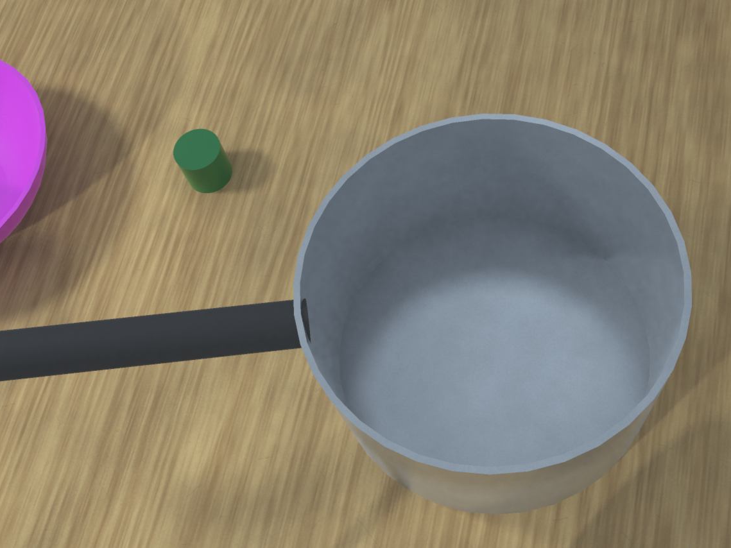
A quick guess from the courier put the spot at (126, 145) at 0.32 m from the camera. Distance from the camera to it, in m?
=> 0.584 m.
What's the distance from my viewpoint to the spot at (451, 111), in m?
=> 0.561 m.
